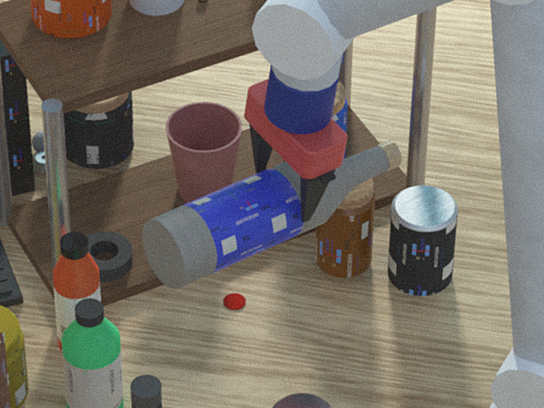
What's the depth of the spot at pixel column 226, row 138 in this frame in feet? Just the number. 9.2
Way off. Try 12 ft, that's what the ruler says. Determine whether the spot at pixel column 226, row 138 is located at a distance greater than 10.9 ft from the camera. Yes.
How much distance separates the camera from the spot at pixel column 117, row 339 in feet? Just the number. 10.8
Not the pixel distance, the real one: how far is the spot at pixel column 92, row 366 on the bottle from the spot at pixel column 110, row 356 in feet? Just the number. 0.1
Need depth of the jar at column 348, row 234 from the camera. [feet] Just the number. 11.5
